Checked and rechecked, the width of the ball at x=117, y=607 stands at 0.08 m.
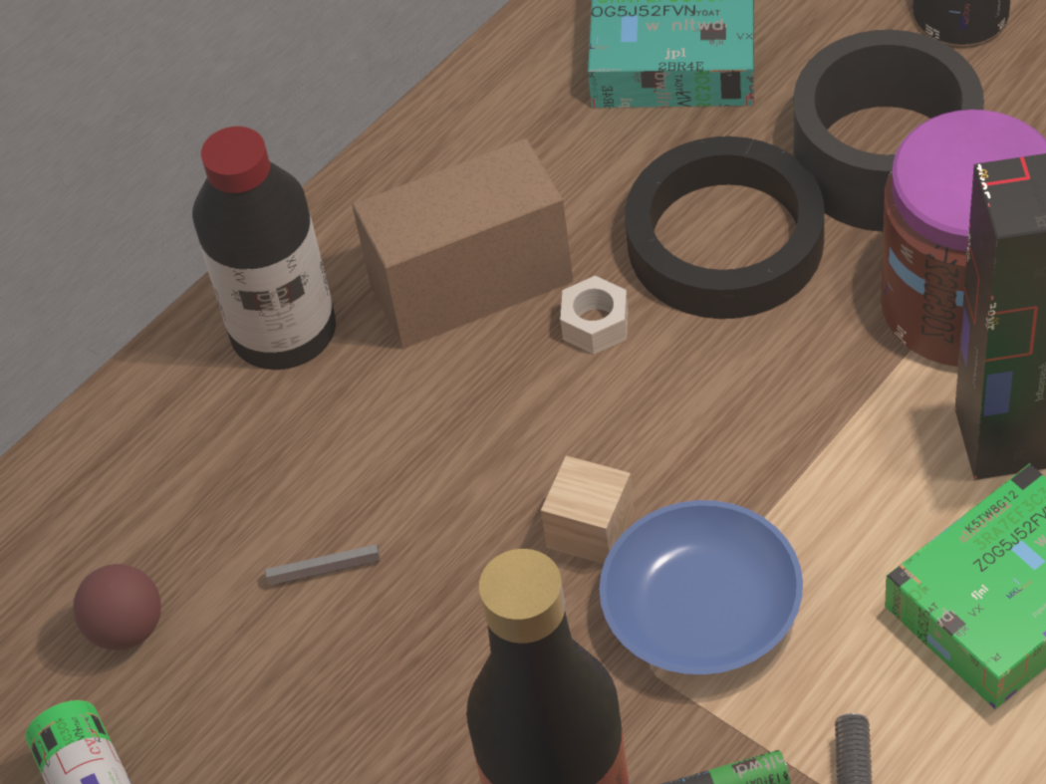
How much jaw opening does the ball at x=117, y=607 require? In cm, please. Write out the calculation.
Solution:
Actual size ~ 8.0 cm (from the question)
Answer: 8.0 cm
